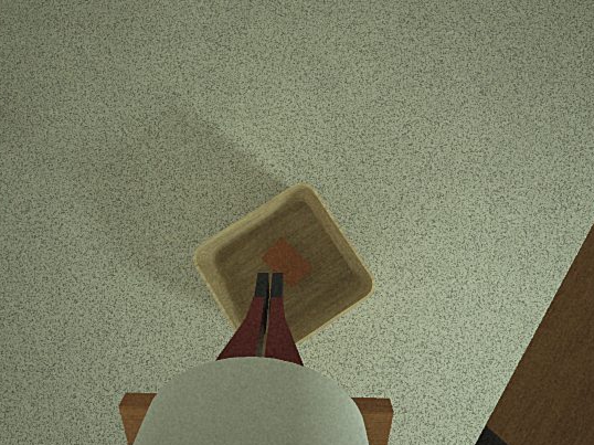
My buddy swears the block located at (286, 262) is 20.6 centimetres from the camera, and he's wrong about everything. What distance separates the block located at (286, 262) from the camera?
30.1 centimetres
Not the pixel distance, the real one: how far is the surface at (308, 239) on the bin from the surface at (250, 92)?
16.5 centimetres
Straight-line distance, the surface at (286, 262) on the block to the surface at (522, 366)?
132.9 centimetres
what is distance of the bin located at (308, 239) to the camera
32.1 centimetres
